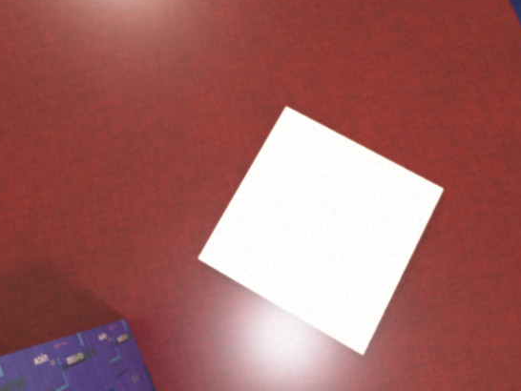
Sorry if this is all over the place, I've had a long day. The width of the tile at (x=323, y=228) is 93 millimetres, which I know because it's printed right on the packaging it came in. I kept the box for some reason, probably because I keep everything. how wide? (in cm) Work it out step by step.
True span ≈ 9.3 cm, as given
Answer: 9.3 cm
